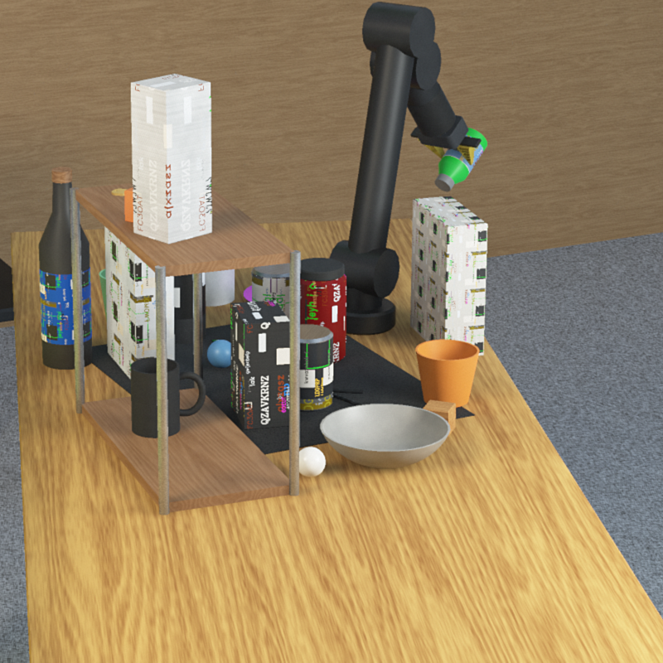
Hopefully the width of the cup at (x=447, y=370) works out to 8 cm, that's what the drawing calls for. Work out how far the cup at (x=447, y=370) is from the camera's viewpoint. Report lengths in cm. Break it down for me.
Physical span ≈ 7.9 cm
Edge pixels: (418, 368), (473, 375)
Span in pixels = √((473 - 418)² + (375 - 368)²) = 55 px
Focal length ≈ 2310 px
Distance from the camera = focal length × physical span / span in pixels = 2310 × 7.9 / 55 = 331.8 cm
